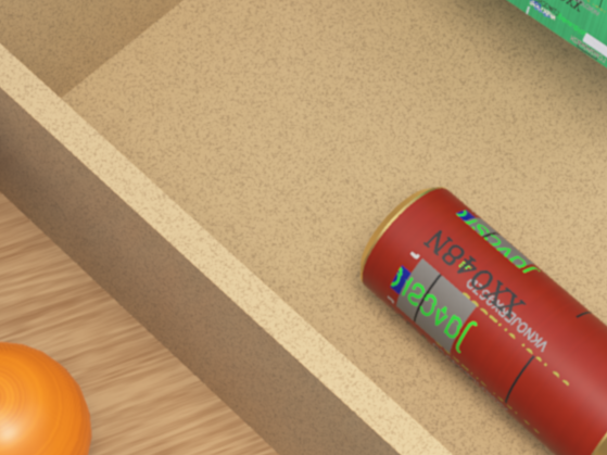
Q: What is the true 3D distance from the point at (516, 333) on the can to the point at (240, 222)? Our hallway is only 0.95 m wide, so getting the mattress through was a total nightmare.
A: 0.149 m.
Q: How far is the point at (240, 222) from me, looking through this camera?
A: 0.976 m.
